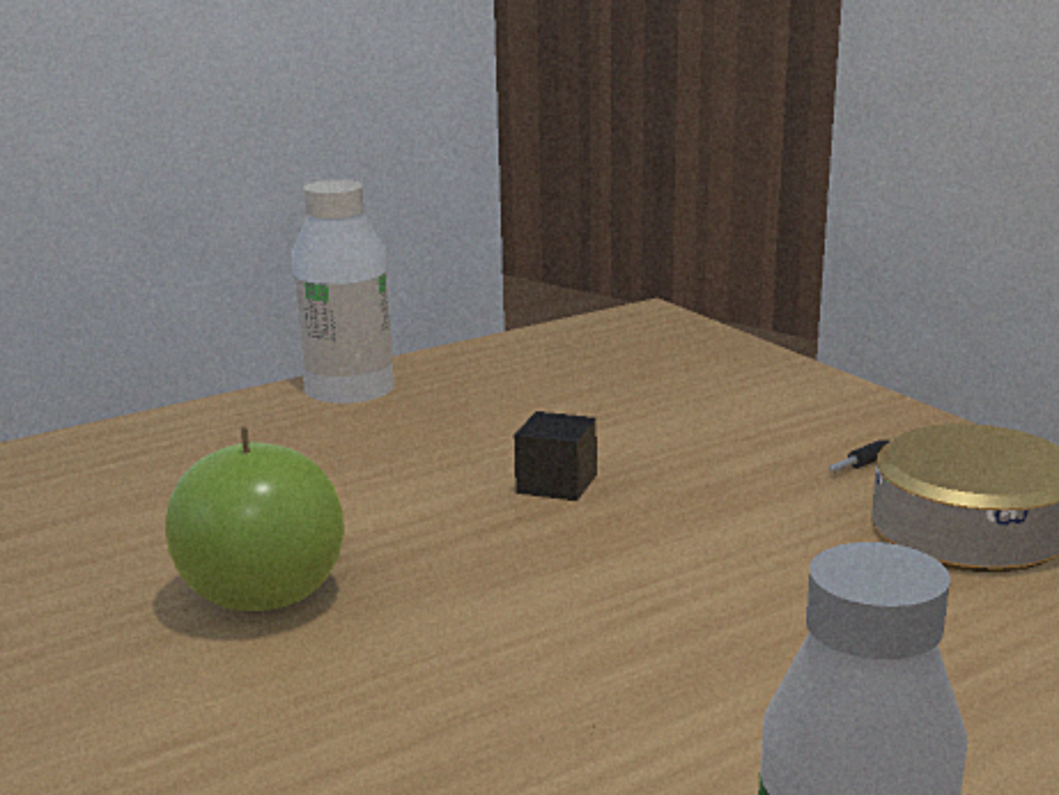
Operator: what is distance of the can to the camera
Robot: Approx. 586 mm
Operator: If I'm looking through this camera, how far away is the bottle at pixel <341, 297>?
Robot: Approx. 758 mm
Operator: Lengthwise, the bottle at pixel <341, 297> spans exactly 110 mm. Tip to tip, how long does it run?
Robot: 110 mm
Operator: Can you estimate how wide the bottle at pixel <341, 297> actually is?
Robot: Approx. 45 mm
